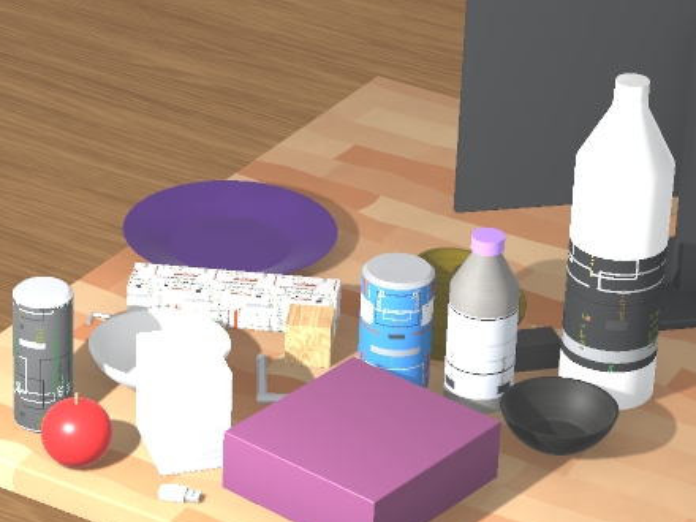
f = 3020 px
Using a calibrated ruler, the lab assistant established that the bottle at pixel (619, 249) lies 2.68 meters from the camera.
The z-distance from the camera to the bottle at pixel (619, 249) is 2.68 meters.
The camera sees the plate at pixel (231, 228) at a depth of 3.03 meters.
